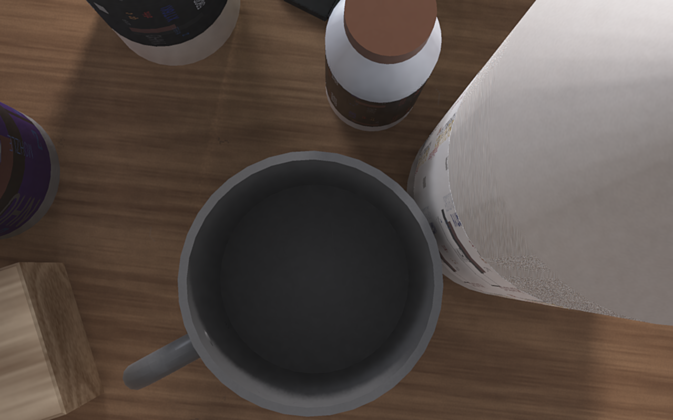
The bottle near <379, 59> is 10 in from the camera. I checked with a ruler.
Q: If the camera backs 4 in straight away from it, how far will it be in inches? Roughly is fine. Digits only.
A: 14
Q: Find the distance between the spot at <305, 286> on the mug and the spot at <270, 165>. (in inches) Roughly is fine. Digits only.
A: 4
